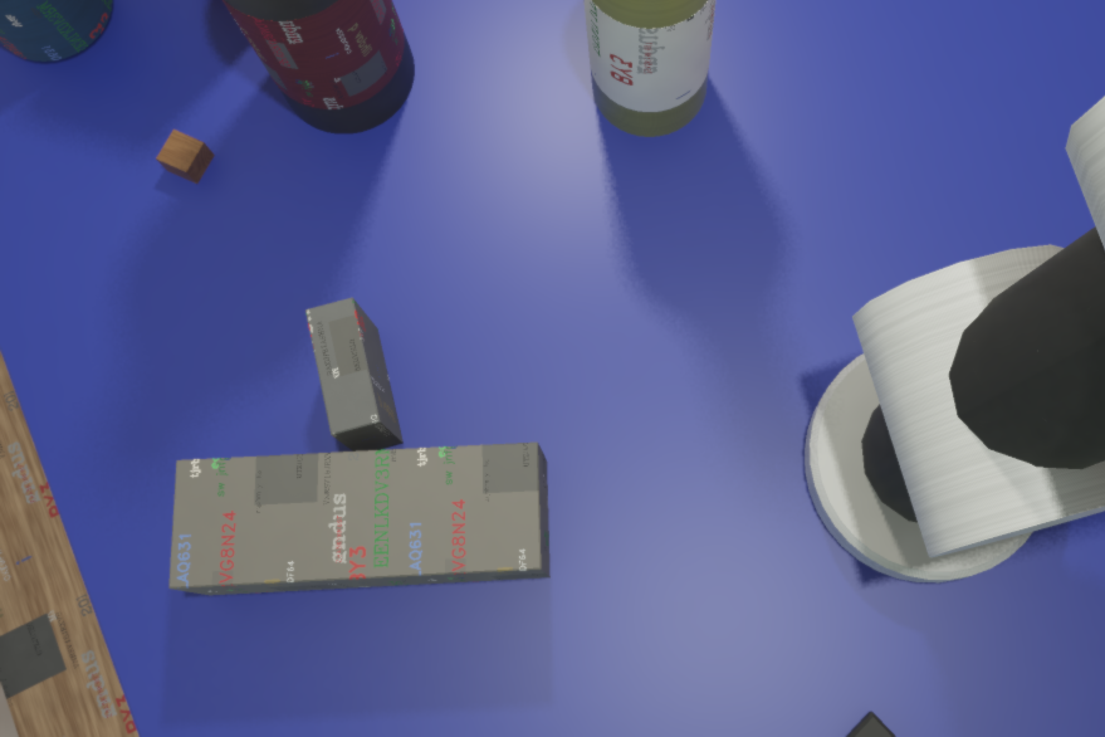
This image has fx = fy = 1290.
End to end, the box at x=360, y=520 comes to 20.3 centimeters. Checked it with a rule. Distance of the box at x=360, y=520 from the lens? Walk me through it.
Actual size: about 20.3 cm (given)
Edges: (172, 528), (547, 509)
Size in the image = sqrt((547 - 172)^2 + (528 - 509)^2) = 375 px
Depth = focal length * actual size / size in the image = 1290 * 20.3 / 375 = 69.8 cm
